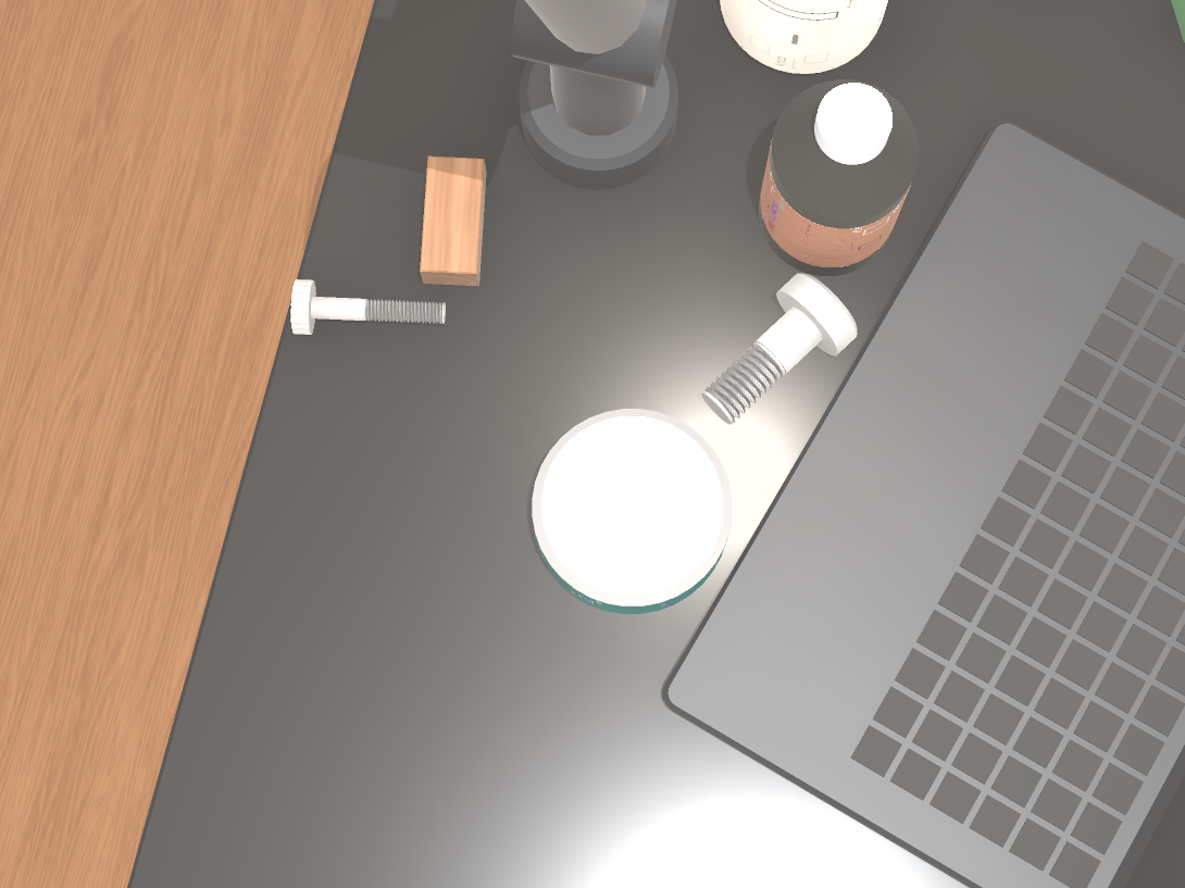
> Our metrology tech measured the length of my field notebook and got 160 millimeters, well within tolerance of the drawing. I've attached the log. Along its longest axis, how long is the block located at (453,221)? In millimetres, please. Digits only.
56
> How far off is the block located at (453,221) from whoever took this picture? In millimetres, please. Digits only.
1039
